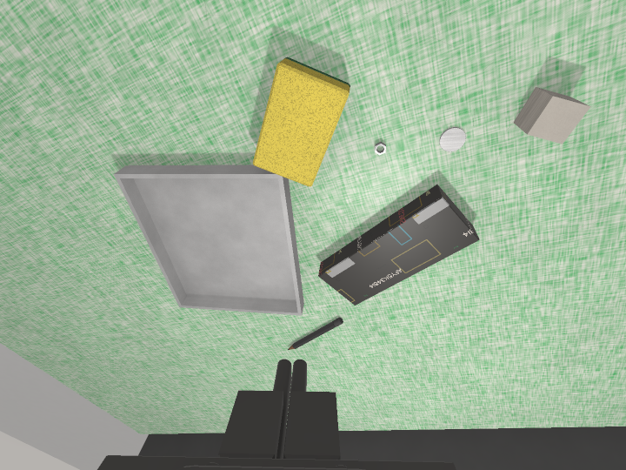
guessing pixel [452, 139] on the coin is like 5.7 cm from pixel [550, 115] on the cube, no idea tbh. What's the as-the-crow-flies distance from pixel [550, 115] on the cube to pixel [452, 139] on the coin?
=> I'd say 6.8 cm.
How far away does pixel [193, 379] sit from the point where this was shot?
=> Roughly 61.8 cm from the viewpoint.
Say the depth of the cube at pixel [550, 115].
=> Maybe 22.5 cm.
